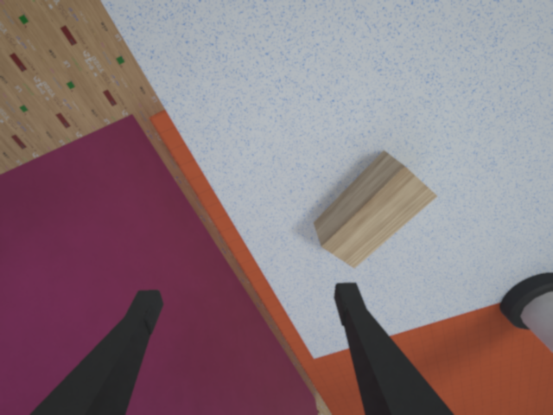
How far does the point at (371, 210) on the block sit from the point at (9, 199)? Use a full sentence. The point at (371, 210) on the block and the point at (9, 199) are 564 mm apart.
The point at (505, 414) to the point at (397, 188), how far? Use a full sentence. The direct distance between the point at (505, 414) and the point at (397, 188) works out to 629 mm.
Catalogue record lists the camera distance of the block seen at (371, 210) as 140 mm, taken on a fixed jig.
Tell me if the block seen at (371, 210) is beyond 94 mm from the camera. yep
